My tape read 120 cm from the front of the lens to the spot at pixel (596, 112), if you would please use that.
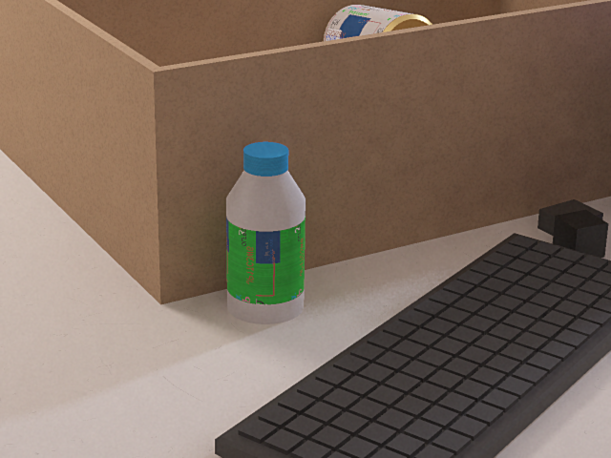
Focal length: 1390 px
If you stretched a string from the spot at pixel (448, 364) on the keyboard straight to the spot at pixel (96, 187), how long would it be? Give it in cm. 34.5
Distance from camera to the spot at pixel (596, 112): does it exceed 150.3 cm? No.
